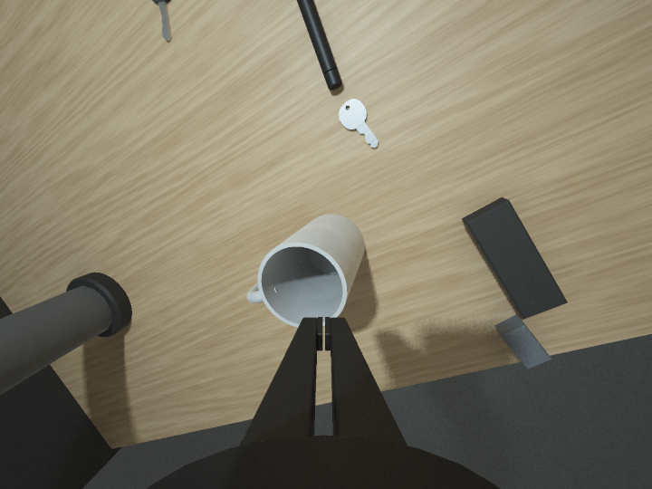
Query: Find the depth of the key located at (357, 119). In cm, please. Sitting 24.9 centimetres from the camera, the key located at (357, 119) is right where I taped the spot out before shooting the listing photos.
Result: 24.9 centimetres
